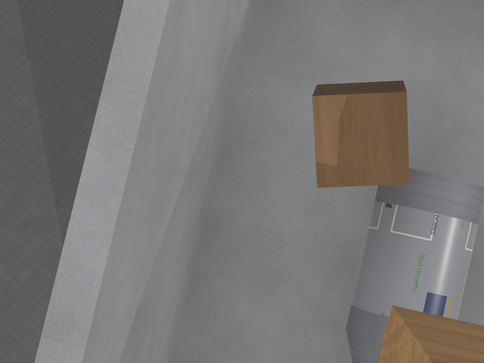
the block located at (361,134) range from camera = 329 mm
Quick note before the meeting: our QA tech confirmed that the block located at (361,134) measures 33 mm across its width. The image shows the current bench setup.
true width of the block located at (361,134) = 33 mm
